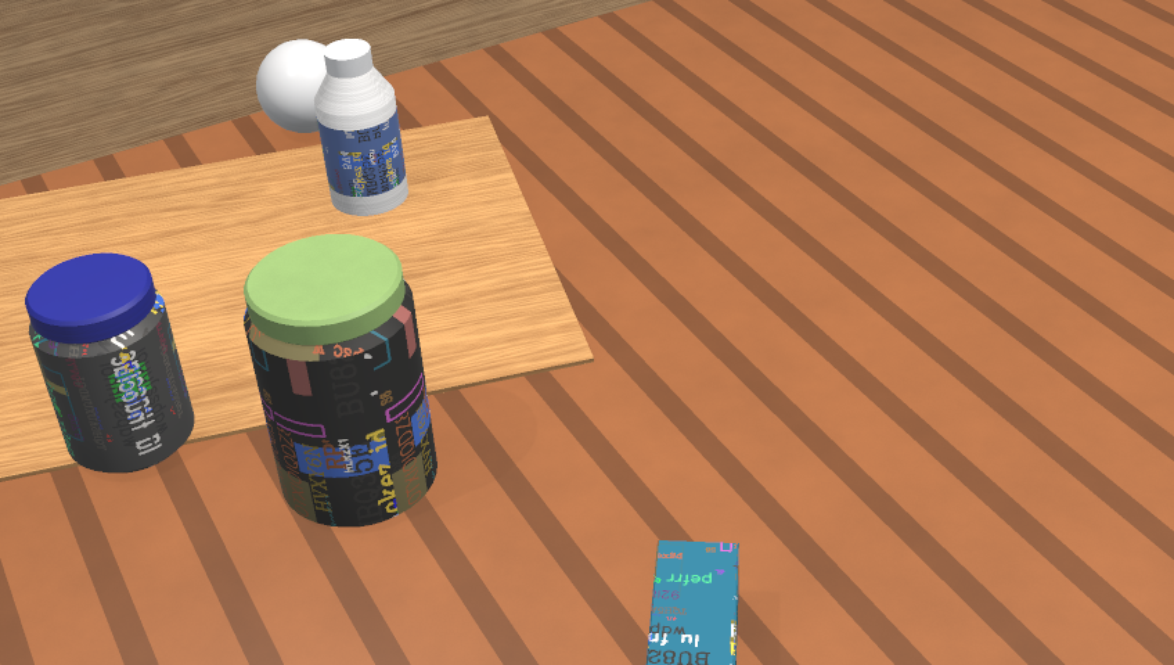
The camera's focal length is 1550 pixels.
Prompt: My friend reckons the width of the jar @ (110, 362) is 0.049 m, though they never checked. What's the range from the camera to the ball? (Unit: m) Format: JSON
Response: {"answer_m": 1.088}

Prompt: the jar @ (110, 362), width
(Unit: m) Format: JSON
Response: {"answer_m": 0.068}

